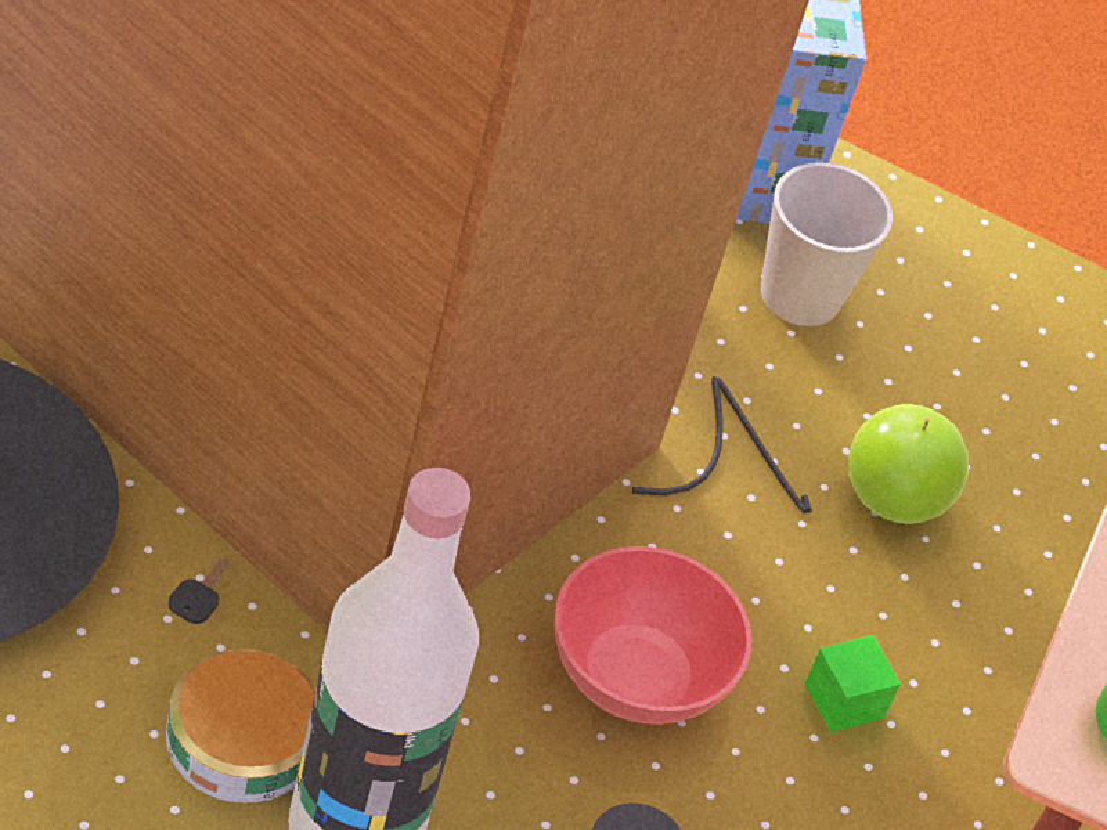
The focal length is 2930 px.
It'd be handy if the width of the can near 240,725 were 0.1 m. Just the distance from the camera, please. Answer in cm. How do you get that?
Actual size ≈ 7.6 cm
Opposite edges: (168, 710), (304, 739)
Apparent size = sqrt((304 - 168)^2 + (739 - 710)^2) = 139 px
Distance = focal length * actual size / apparent size = 2930 * 7.6 / 139 = 160.2 cm
